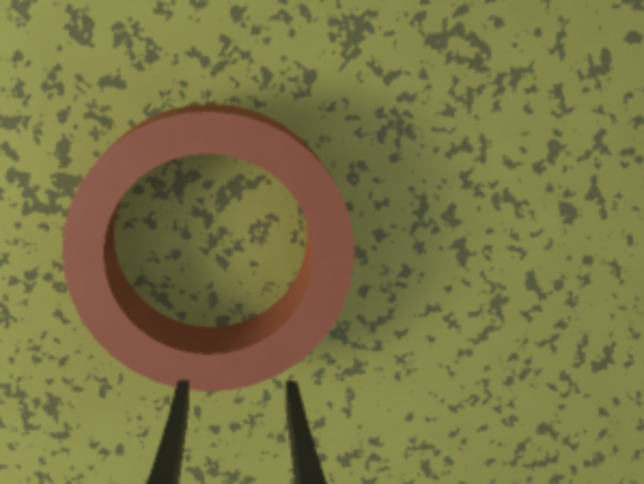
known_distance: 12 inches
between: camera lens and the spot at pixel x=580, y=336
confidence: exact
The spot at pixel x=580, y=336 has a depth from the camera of 12 inches.
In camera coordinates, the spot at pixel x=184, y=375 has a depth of 10.4 inches.
